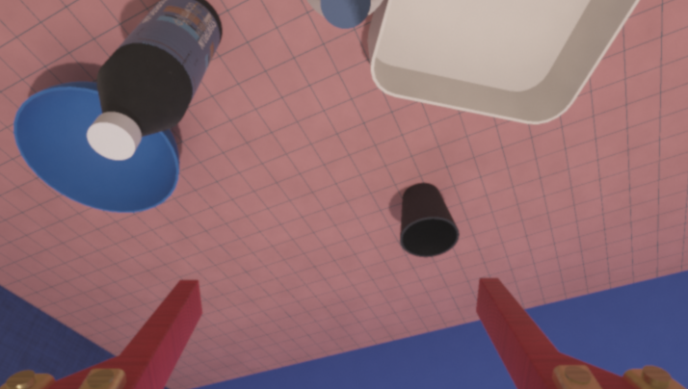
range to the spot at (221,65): 0.48 m
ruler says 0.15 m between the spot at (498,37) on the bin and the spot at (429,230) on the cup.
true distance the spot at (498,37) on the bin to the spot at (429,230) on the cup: 0.15 m
